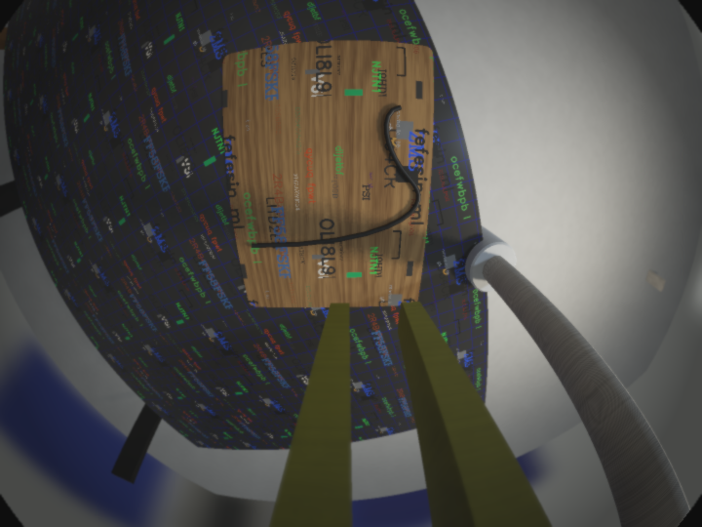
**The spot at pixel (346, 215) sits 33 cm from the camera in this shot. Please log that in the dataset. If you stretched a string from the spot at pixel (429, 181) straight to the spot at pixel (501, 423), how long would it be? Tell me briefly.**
259.8 cm

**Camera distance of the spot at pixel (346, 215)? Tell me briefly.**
That's 33 cm.

